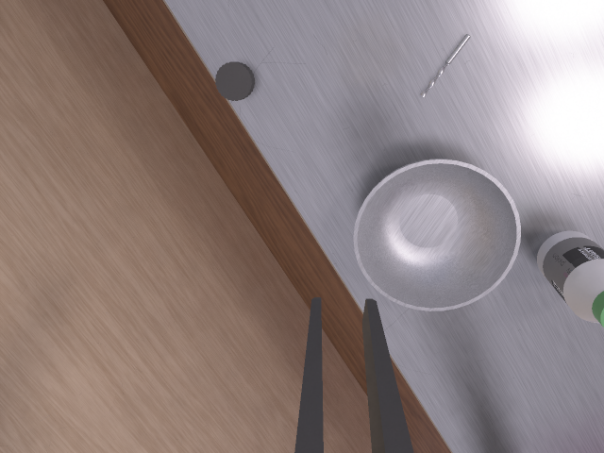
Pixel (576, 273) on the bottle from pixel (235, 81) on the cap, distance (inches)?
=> 12
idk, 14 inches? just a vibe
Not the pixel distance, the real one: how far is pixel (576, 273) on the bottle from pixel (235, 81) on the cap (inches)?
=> 12
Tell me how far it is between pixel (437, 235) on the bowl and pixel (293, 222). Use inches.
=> 33
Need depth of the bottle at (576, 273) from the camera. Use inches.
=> 14
